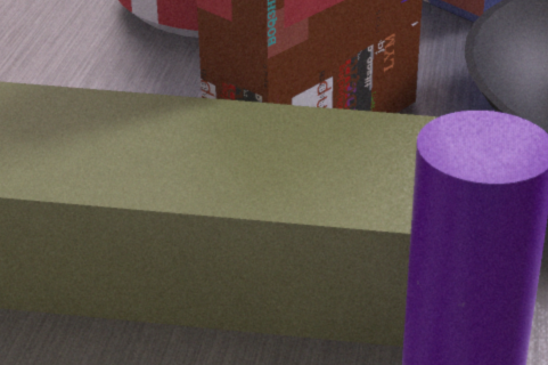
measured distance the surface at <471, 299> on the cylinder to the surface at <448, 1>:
26 centimeters
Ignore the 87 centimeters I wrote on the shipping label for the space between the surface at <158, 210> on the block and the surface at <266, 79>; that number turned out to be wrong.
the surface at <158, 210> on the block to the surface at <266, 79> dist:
7 centimeters
